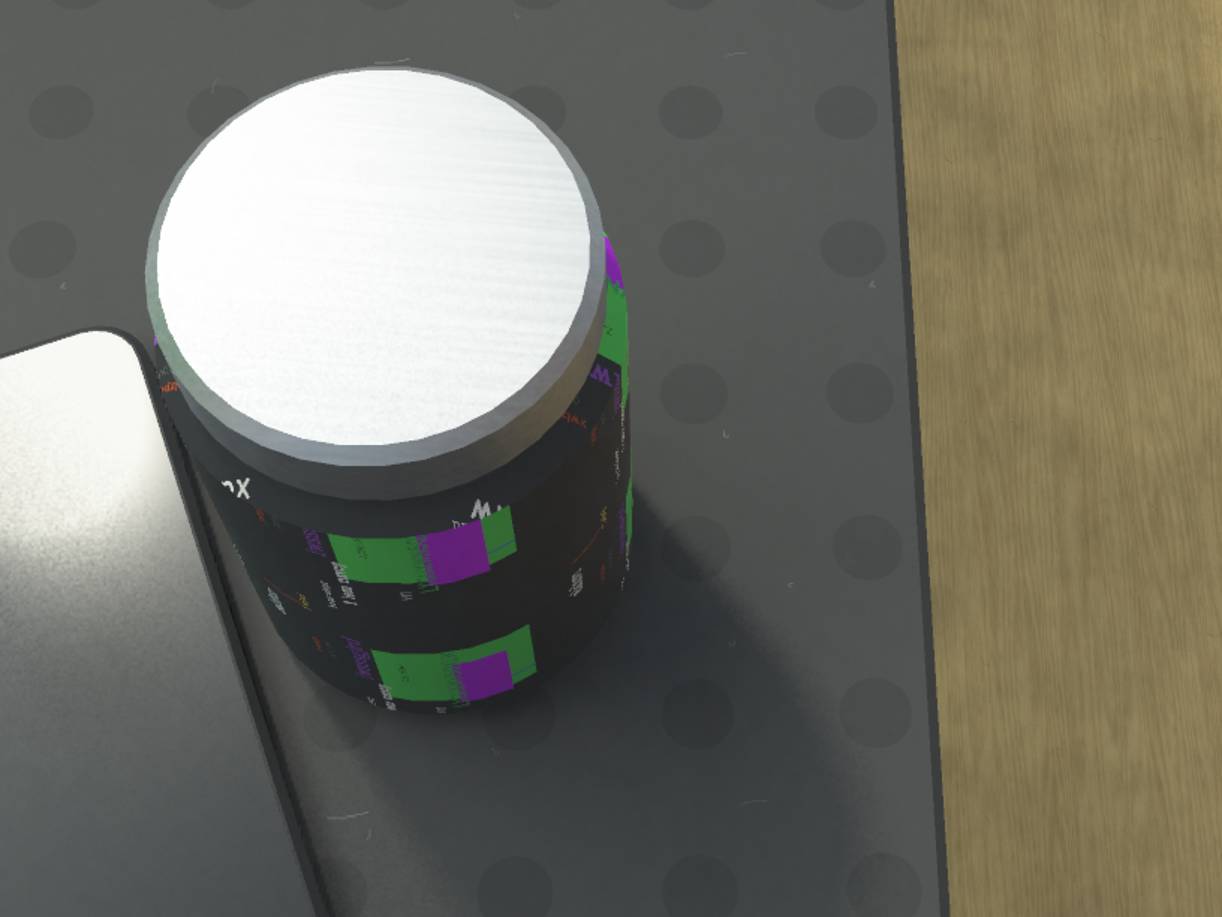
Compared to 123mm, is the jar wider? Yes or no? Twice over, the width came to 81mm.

no

